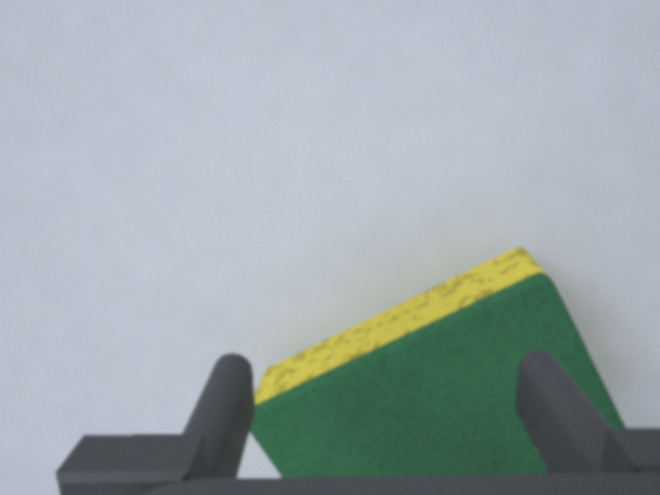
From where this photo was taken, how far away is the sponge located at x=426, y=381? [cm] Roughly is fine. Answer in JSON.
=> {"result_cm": 15}
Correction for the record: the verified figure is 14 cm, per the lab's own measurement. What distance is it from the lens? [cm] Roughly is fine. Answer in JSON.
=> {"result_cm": 14}
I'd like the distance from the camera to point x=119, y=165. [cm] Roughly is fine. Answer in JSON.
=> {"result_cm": 16}
